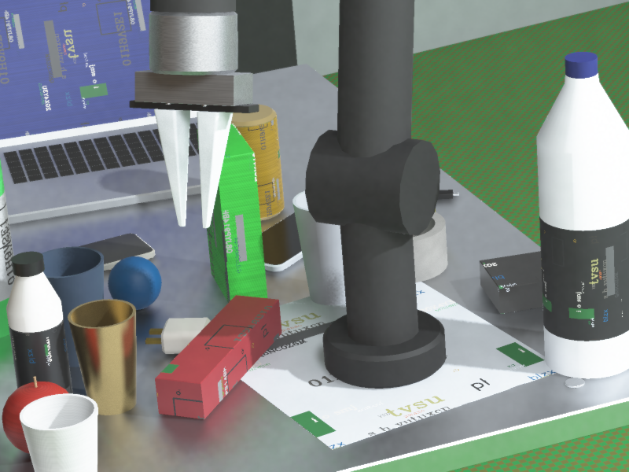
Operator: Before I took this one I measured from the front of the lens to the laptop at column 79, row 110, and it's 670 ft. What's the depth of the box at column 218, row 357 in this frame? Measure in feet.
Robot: About 7.2 ft.
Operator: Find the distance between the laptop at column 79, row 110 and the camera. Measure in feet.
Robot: It looks closer to 9.4 ft, so I'd double-check that 670 ft.
